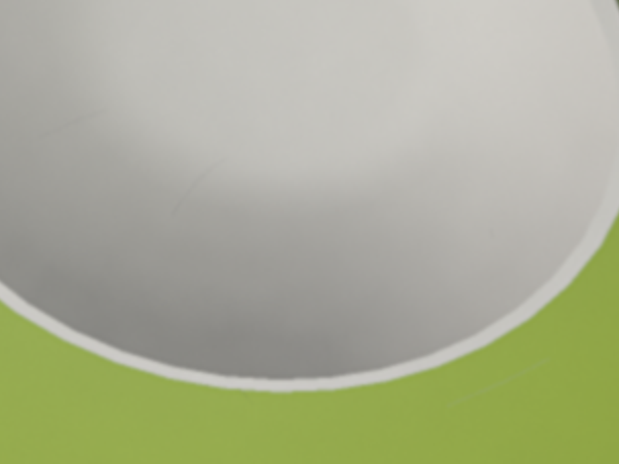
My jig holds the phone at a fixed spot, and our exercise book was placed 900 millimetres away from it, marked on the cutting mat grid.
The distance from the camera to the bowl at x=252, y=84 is 189 millimetres.
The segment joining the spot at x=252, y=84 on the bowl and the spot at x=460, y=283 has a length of 48 millimetres.
